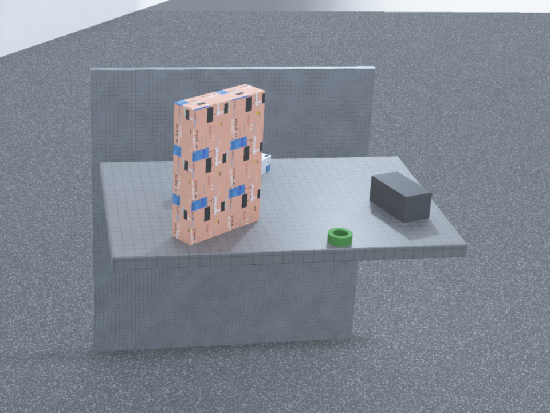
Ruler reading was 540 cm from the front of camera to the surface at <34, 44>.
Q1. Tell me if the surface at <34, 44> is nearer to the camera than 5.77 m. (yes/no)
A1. yes

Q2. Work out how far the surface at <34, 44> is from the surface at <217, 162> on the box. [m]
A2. roughly 3.62 m

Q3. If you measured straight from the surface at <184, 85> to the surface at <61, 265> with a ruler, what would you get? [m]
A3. roughly 0.91 m

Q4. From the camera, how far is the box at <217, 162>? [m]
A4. roughly 2.01 m

